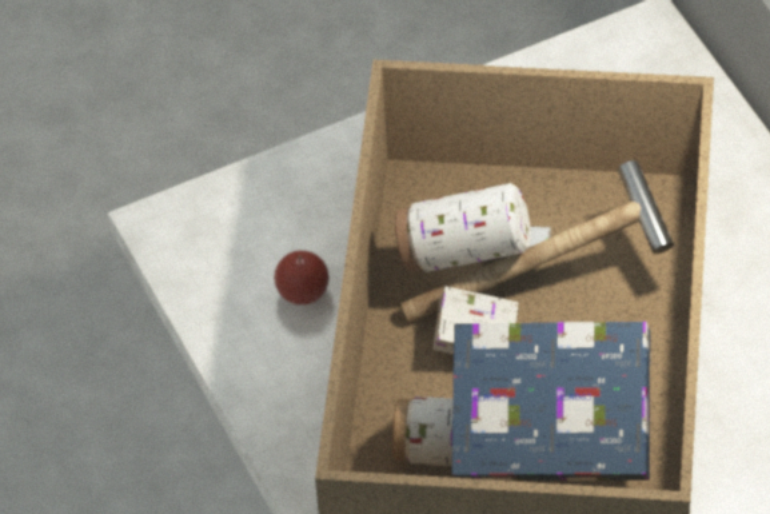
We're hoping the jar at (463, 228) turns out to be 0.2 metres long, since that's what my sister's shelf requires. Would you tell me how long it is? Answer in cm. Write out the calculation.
Depth ≈ 380.7 cm
Edge pixels: (396, 242), (527, 216)
Size in pixels = sqrt((527 - 396)^2 + (242 - 216)^2) = 134 px
Focal length ≈ 3310 px
True size = depth * size in pixels / focal length = 380.7 * 134 / 3310 = 15.4 cm
